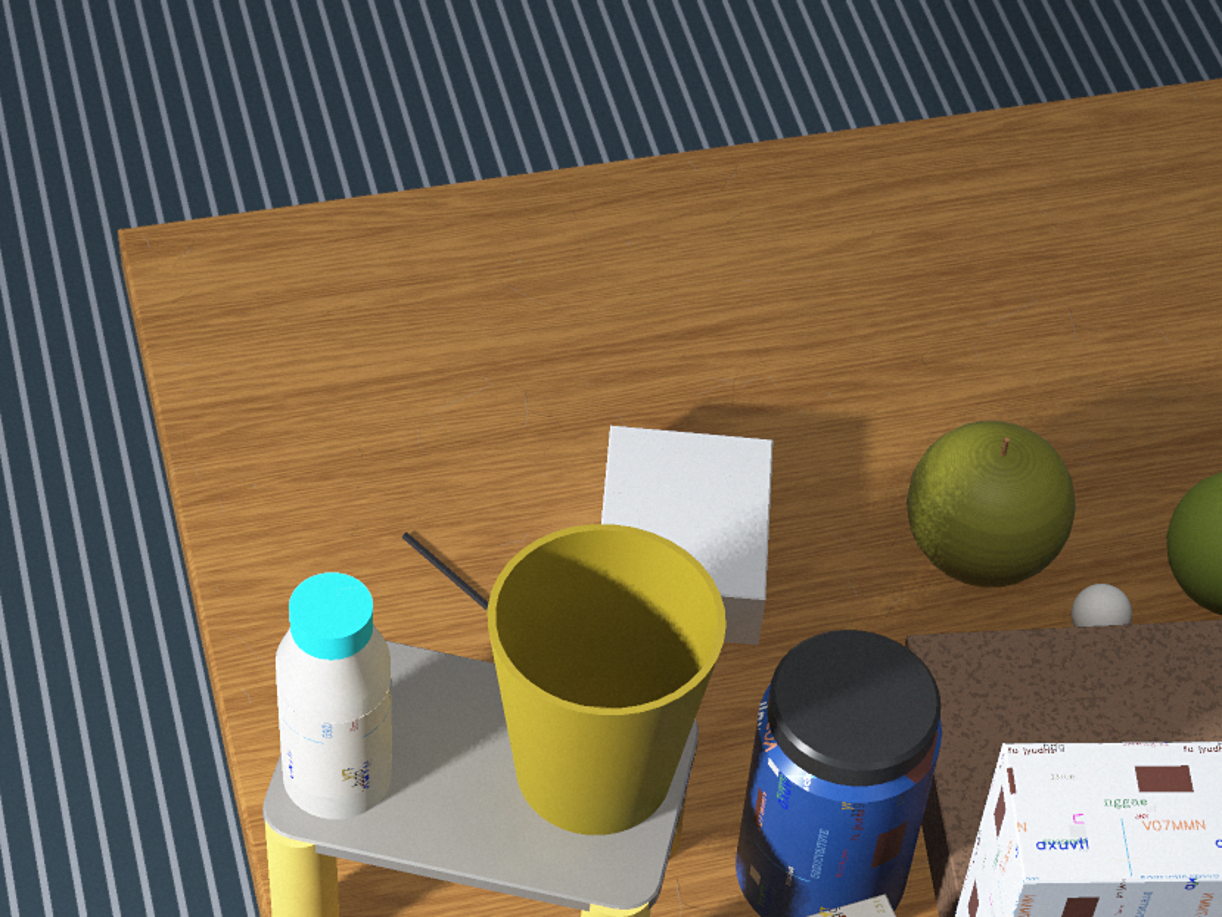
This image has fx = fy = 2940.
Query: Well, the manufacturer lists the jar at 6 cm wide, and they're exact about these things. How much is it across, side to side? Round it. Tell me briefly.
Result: The jar measures 6 cm across.
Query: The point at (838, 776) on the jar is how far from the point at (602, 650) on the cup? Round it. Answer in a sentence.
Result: Measured in 3D, the distance from the point at (602, 650) on the cup to the point at (838, 776) on the jar is 9 cm.
